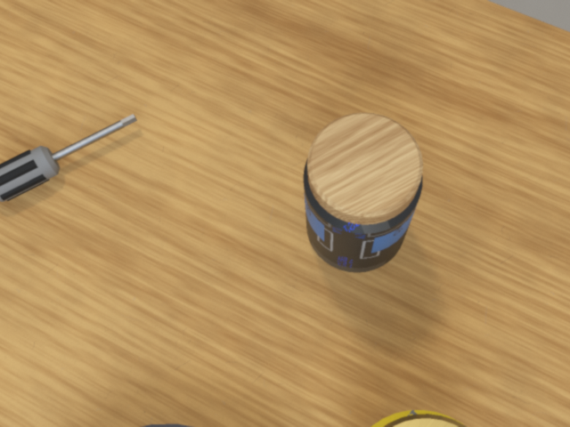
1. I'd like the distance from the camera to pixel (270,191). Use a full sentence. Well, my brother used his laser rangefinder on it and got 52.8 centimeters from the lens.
Pixel (270,191) sits 52.8 centimeters from the camera.
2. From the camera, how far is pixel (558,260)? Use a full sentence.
The camera sees pixel (558,260) at a depth of 49.4 centimeters.
